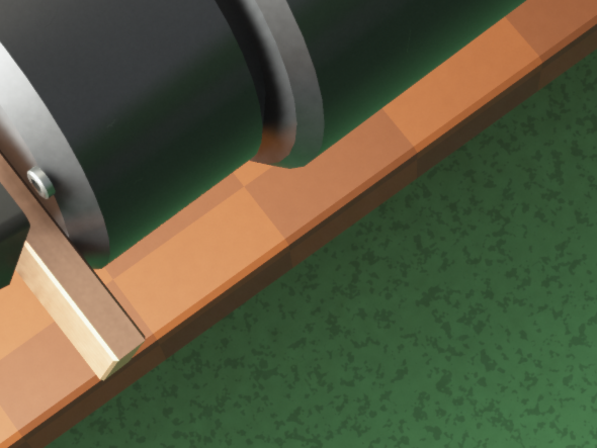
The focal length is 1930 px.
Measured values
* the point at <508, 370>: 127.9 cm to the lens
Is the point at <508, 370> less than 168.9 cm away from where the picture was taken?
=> yes
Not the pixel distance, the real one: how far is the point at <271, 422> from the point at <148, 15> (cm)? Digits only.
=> 101.7
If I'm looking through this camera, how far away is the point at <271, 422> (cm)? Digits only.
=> 127.6
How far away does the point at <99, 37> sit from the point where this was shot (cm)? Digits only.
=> 26.9
